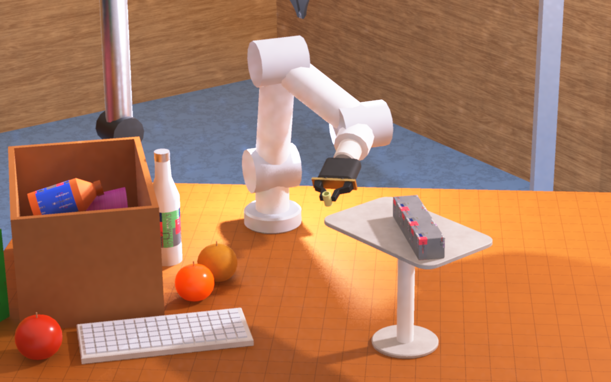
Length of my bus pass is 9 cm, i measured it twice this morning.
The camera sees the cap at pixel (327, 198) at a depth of 275 cm.
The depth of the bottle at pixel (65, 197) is 282 cm.
